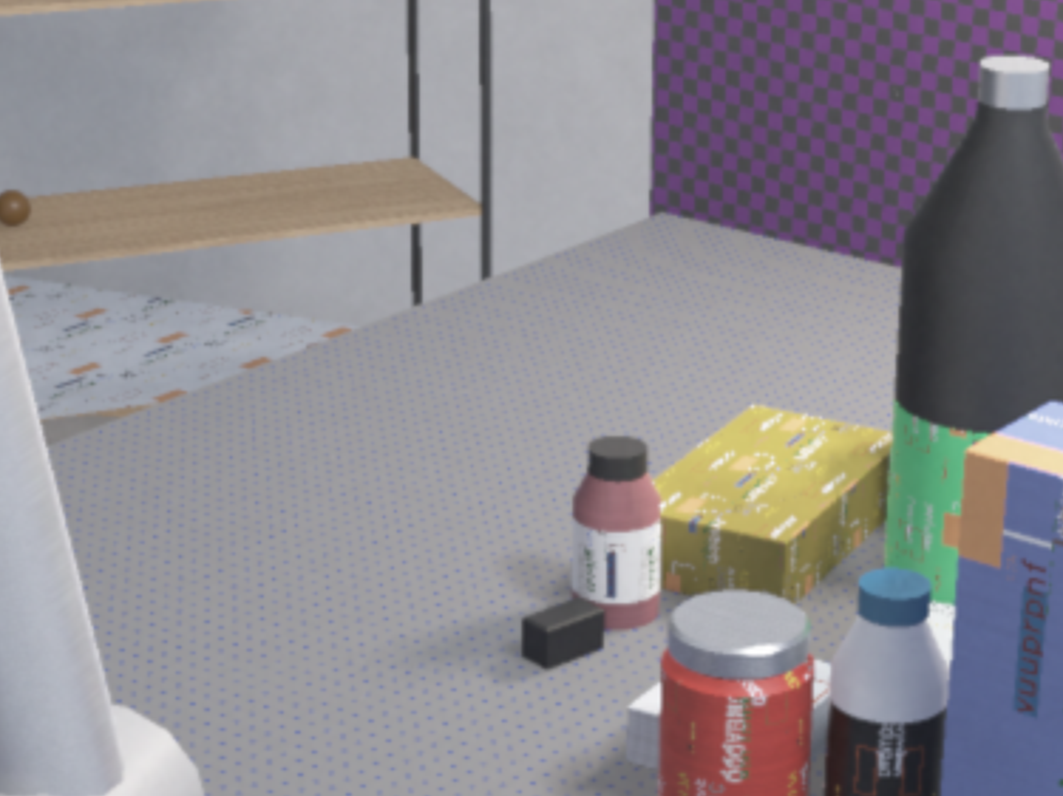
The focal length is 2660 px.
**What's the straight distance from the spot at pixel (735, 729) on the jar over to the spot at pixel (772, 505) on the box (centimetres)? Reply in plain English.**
A string stretched from the spot at pixel (735, 729) on the jar to the spot at pixel (772, 505) on the box would measure 30.4 cm.

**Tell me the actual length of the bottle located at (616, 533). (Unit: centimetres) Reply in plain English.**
The true length of the bottle located at (616, 533), not its pixel size, is 9.8 cm.

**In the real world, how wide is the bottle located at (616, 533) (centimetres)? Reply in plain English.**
In reality, the bottle located at (616, 533) is 4.2 cm wide.

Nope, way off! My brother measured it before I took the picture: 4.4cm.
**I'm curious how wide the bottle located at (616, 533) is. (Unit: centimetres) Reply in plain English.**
For the bottle located at (616, 533), the width is 4.4 cm.

